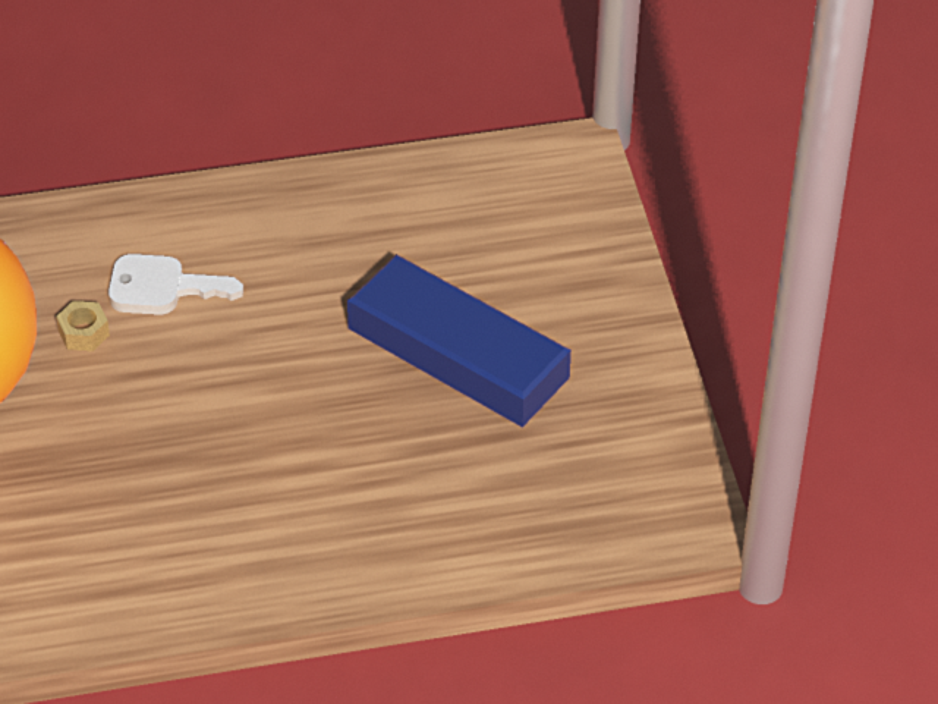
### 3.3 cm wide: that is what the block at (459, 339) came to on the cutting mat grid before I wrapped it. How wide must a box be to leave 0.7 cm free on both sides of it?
4.7 cm.

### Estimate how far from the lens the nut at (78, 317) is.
About 107.6 cm.

